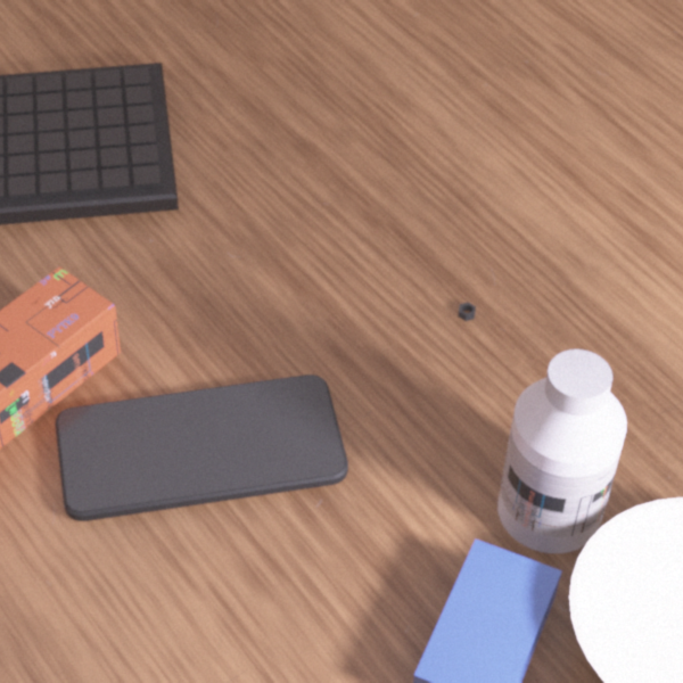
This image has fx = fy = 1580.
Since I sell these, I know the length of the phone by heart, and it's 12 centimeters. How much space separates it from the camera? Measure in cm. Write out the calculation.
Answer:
Actual size = 12.0 cm (your figure)
Edges: (59, 466), (338, 428)
Apparent size = sqrt((338 - 59)**2 + (466 - 428)**2) = 282 px
Distance from the camera = focal length * actual size / apparent size = 1580 * 12.0 / 282 = 67.2 cm
